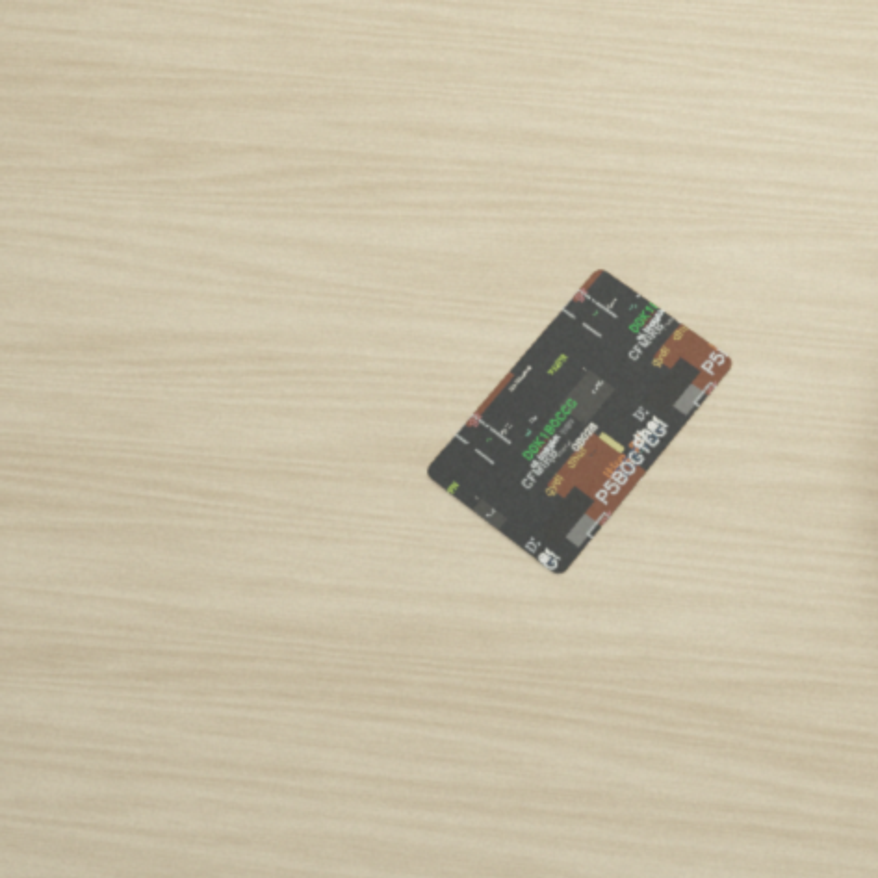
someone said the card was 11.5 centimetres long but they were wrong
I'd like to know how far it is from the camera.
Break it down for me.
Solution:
Physical span ≈ 8.5 cm
Endpoints: (492, 524), (664, 312)
Apparent span = √((664 − 492)² + (524 − 312)²) = 273 px
Focal length ≈ 1630 px
Depth = focal length × physical span ÷ apparent span = 1630 × 8.5 ÷ 273 = 50.8 cm
